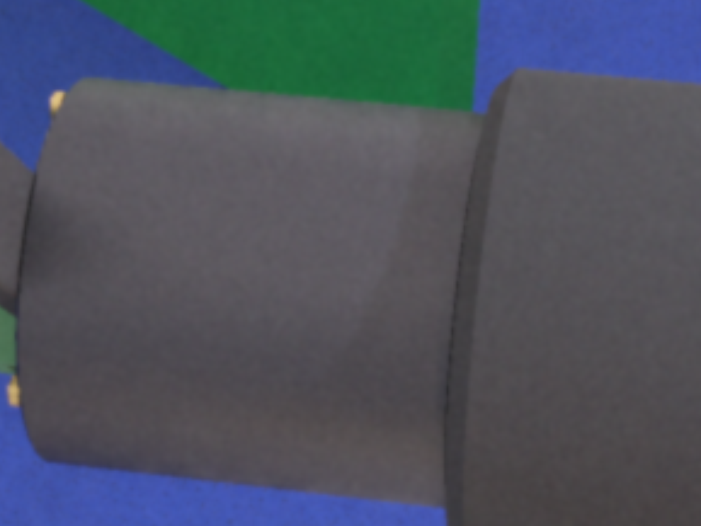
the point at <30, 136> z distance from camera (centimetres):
189.2
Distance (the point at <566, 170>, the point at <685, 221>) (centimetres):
1.8
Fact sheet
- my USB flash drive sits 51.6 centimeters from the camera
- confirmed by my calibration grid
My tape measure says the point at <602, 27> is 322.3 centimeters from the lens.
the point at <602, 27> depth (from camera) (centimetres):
322.3
